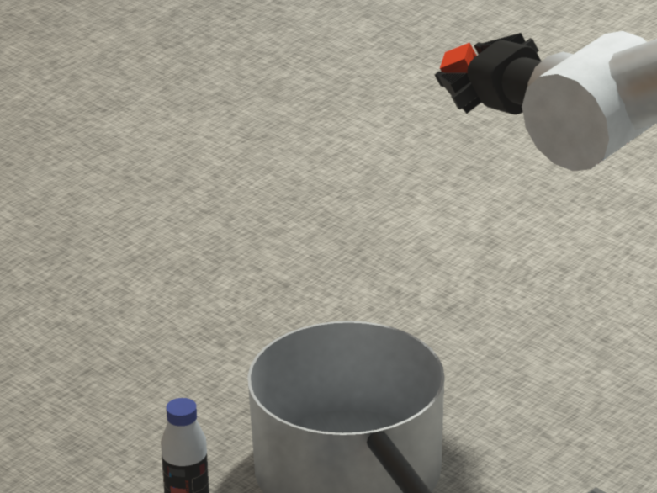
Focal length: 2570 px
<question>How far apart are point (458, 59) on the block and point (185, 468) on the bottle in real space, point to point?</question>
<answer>0.51 m</answer>
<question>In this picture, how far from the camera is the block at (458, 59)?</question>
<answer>2.66 m</answer>
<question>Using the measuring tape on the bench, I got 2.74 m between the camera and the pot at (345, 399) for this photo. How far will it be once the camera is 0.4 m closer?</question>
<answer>2.34 m</answer>
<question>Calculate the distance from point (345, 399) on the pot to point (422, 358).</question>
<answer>0.12 m</answer>
